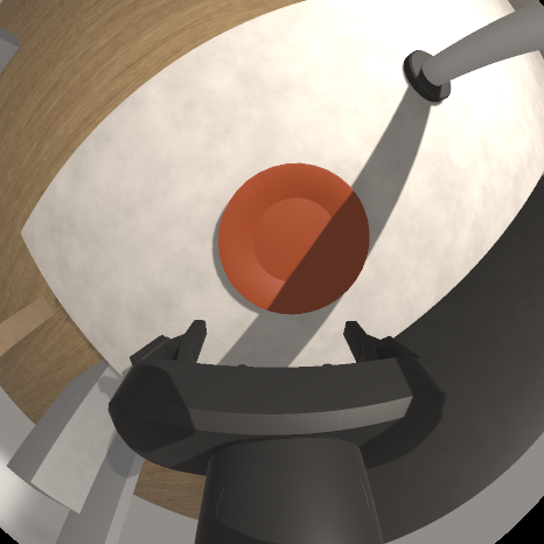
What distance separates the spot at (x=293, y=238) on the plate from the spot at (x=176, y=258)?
154 mm
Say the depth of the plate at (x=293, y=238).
289 mm
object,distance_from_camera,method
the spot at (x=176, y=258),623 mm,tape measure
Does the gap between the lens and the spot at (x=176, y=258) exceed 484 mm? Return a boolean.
True
